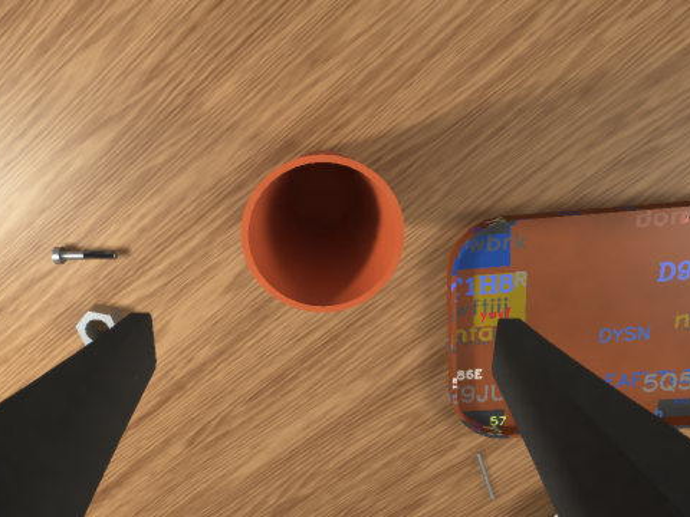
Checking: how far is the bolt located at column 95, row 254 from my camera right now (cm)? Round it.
33
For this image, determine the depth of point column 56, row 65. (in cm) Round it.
30
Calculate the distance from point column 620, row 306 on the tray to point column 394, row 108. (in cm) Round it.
20
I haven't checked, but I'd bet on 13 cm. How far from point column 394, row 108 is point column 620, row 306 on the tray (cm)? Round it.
20
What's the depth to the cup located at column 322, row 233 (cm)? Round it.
32
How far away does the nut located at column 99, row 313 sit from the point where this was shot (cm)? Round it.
34
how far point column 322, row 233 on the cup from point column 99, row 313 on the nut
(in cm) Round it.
16
